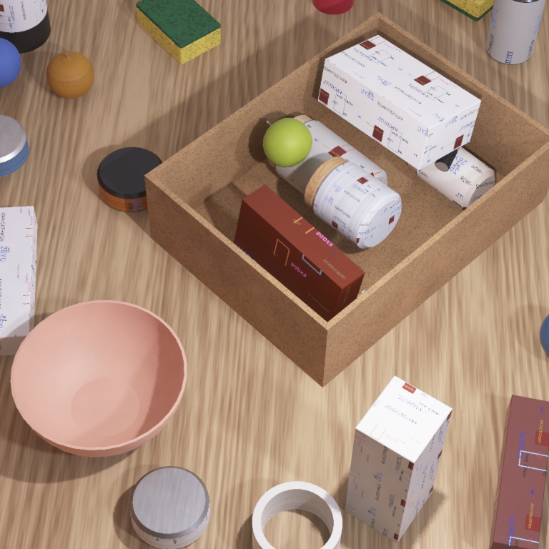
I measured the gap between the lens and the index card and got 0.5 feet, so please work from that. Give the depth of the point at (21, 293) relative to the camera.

~5.1 feet

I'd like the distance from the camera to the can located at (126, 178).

~5.5 feet

